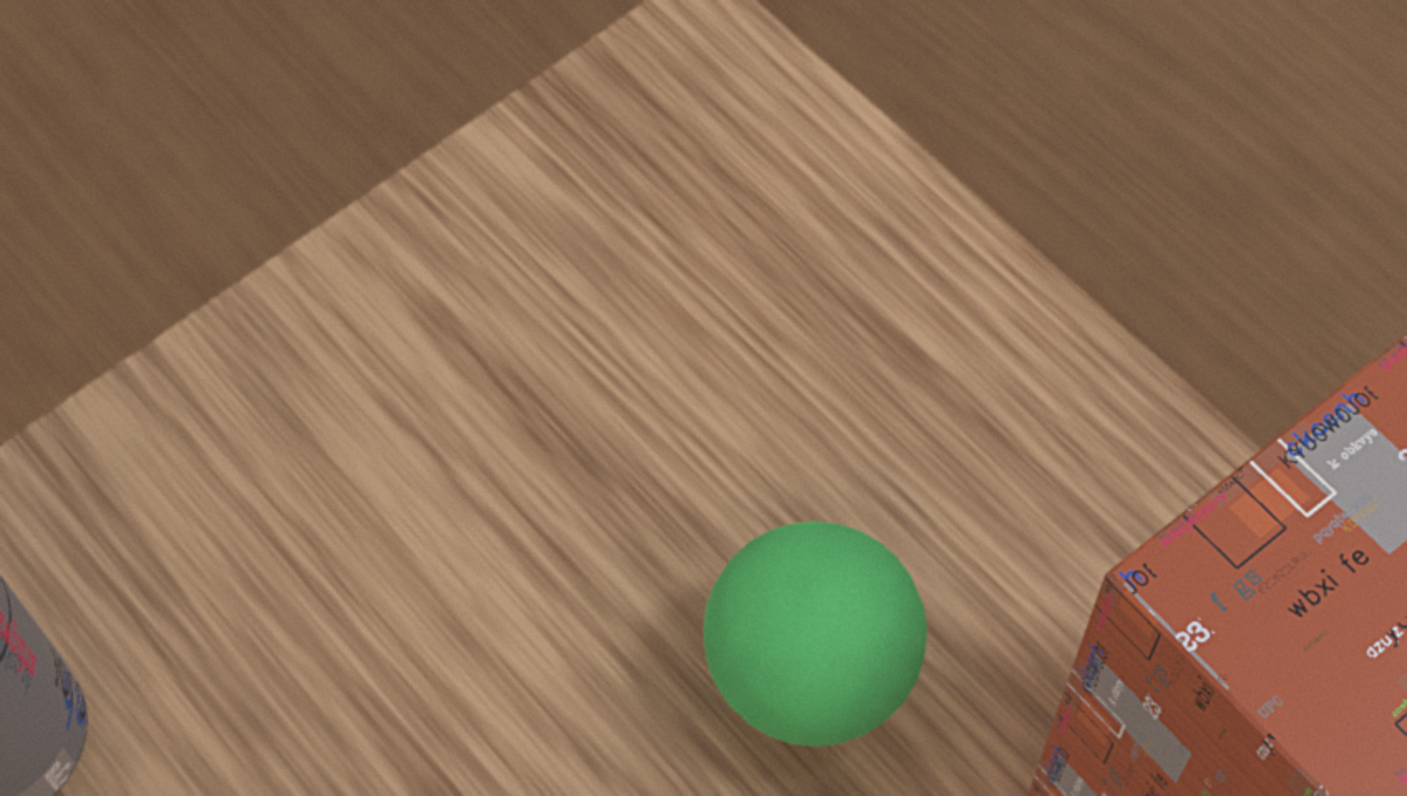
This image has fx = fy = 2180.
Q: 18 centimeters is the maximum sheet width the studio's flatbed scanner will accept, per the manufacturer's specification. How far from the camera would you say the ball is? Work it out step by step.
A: Physical span: about 5.5 cm
Endpoints: (736, 553), (893, 711)
Span in pixels = sqrt((893 - 736)^2 + (711 - 553)^2) = 223 px
Depth = focal length * physical span / span in pixels = 2180 * 5.5 / 223 = 53.8 cm
